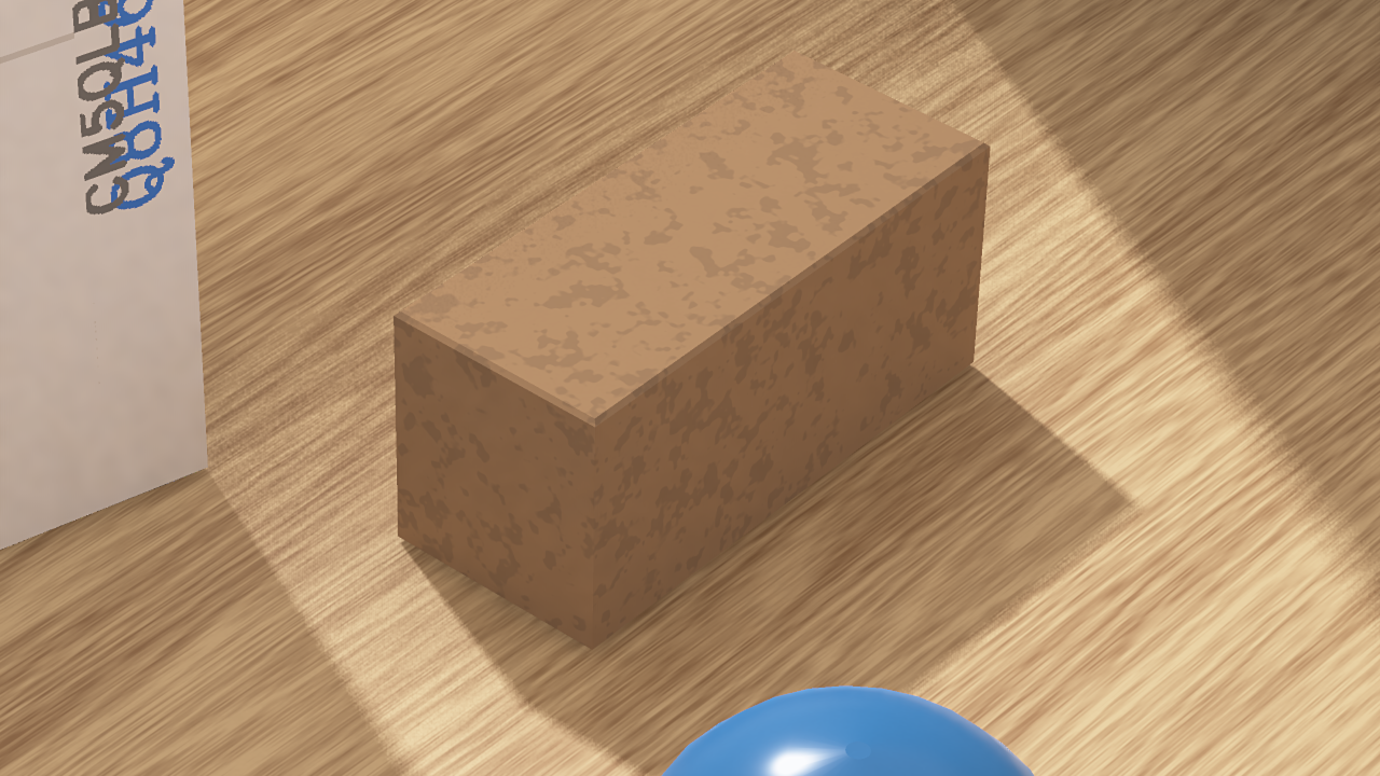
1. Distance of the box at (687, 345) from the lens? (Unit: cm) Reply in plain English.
About 72.4 cm from the camera.
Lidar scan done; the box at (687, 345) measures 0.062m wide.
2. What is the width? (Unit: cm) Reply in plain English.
6.2 cm, as you mentioned.
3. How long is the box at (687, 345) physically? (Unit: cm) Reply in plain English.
11.4 cm end to end.
